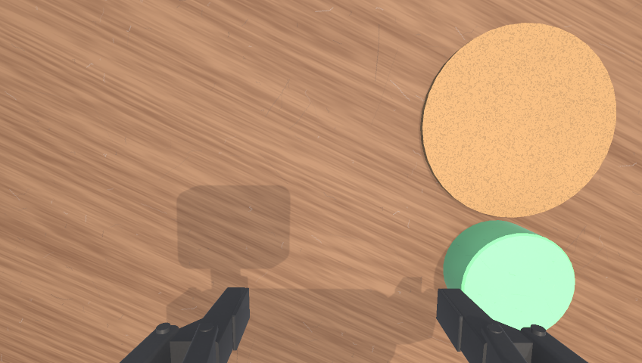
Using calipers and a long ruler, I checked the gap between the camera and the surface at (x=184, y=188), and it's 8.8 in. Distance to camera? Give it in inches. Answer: 8.8 in
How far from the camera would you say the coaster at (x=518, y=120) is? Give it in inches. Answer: about 8.2 in
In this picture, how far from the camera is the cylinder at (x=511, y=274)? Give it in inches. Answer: about 7.7 in
